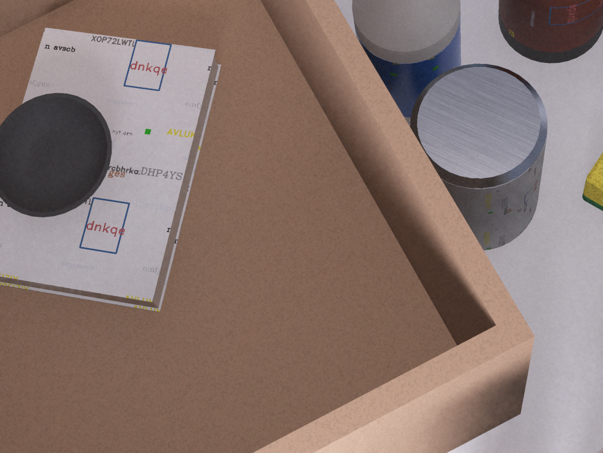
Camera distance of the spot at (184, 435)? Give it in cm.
76.8
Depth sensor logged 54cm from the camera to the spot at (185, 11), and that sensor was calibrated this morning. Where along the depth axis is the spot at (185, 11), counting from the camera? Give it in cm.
54
